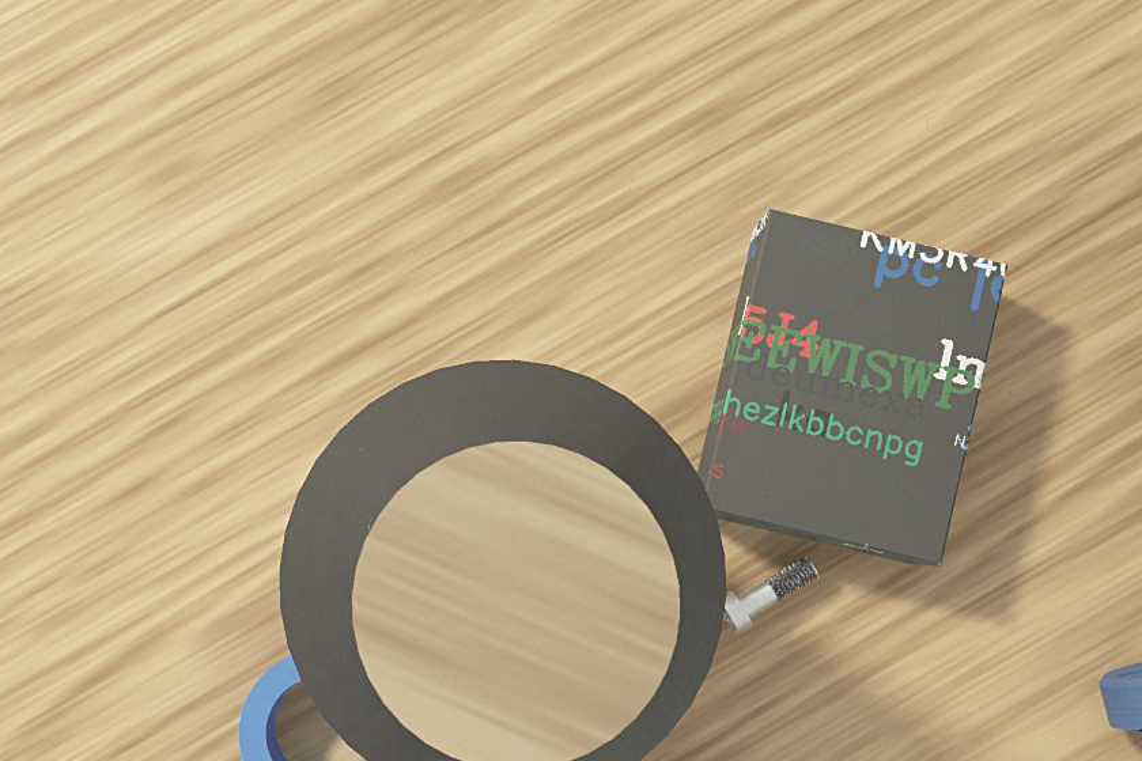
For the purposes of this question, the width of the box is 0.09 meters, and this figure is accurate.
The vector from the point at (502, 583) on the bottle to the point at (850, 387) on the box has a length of 0.376 meters.
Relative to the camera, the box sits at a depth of 0.522 meters.
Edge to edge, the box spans 0.09 meters.
